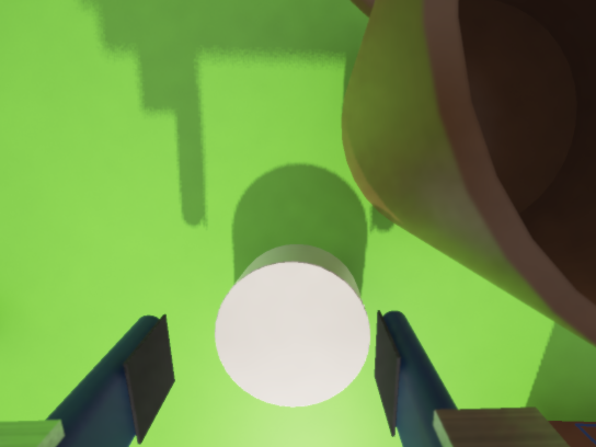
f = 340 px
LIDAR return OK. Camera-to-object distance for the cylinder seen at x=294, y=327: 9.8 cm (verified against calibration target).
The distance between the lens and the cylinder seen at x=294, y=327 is 9.8 cm.
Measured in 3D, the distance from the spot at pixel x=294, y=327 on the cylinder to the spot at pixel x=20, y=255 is 10.3 cm.
